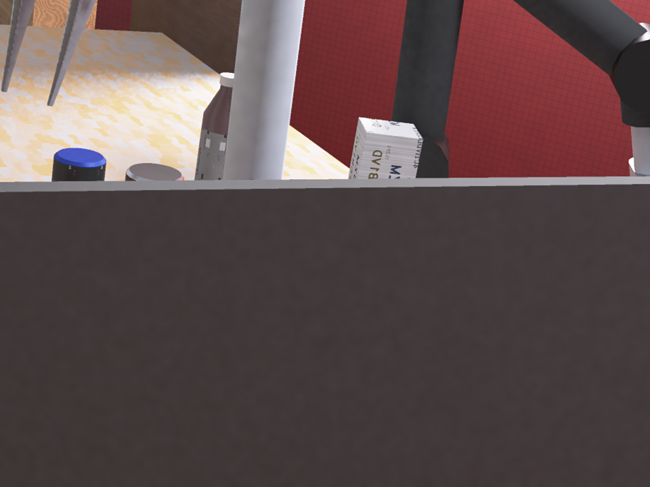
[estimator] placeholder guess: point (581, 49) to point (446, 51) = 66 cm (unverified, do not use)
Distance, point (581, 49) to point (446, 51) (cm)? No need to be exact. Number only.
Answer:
18
